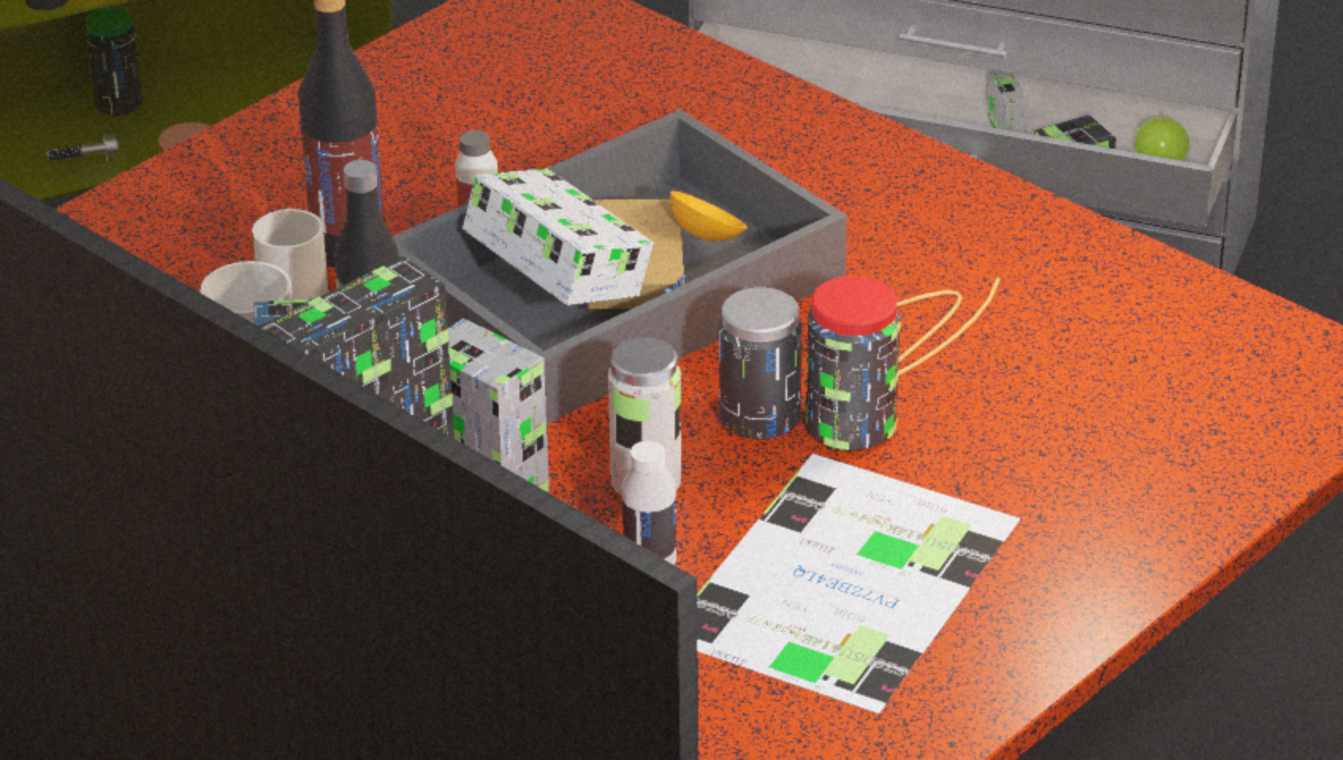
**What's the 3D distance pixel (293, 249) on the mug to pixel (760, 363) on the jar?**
around 0.49 meters

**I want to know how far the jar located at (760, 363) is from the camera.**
around 3.16 meters

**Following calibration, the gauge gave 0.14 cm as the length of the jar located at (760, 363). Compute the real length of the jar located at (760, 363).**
I think there's been a mix-up: it looks like 0.14 meters, not 0.14 cm.

